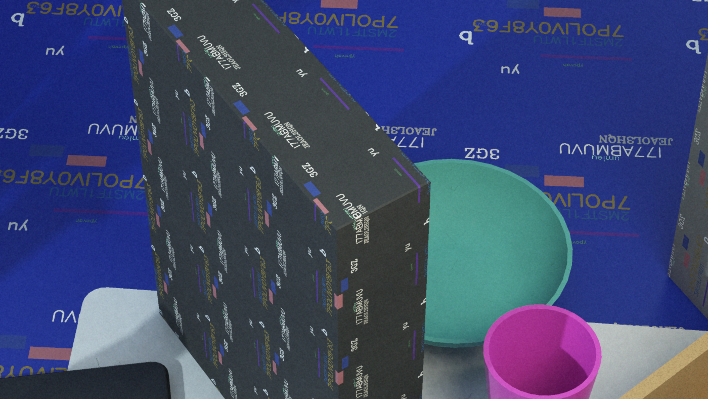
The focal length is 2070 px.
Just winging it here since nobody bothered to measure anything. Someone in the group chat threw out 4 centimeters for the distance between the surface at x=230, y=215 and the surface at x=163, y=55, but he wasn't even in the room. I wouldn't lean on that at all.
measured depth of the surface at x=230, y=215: 108 centimeters.
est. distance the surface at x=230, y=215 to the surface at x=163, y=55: 9 centimeters.
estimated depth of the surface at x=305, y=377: 109 centimeters.
